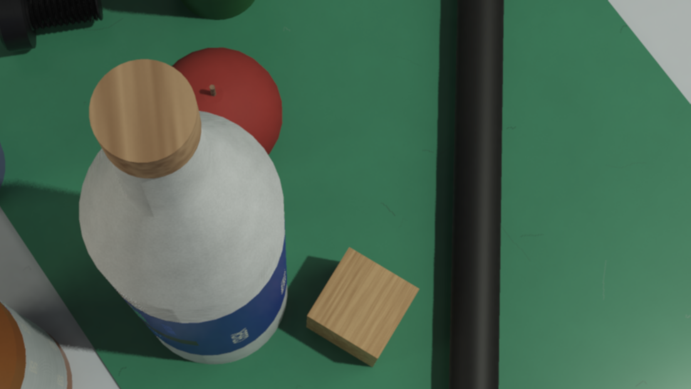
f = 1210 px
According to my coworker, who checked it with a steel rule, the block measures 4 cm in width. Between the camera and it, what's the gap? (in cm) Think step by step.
Physical size = 4.0 cm, as given
Edges: (326, 286), (395, 327)
Apparent size = sqrt((395 - 326)**2 + (327 - 286)**2) = 80 px
Depth = focal length * physical size / apparent size = 1210 * 4.0 / 80 = 60.5 cm
